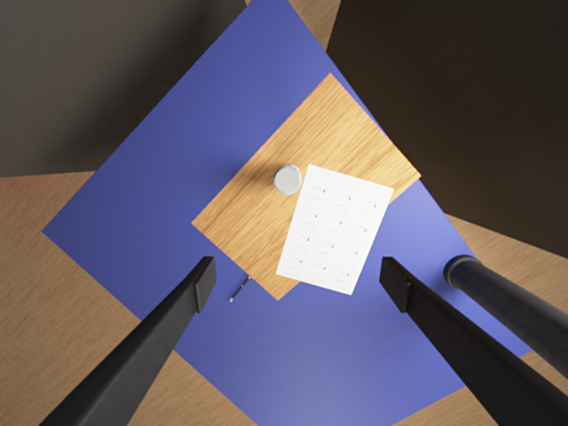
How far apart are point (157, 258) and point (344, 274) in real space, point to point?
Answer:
~50.3cm
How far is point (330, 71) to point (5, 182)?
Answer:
Looks like 219.7cm.
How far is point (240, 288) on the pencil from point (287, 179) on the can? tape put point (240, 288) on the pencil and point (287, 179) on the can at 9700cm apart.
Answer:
Roughly 35.7cm. The 9700cm figure must have the wrong number or unit.
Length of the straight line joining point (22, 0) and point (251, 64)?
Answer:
Somewhere around 38.2cm.
